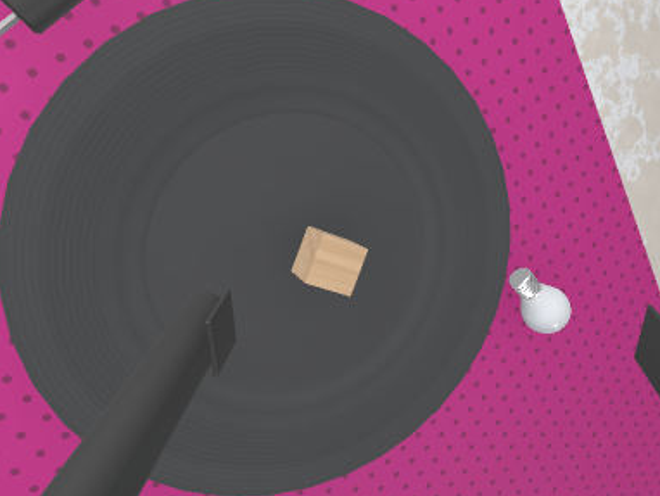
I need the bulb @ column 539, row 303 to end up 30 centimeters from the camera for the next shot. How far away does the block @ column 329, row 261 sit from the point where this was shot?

I'd say 22.7 centimeters.

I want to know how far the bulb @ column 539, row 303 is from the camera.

Looks like 28 centimeters.

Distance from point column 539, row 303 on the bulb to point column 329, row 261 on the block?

roughly 13.3 centimeters

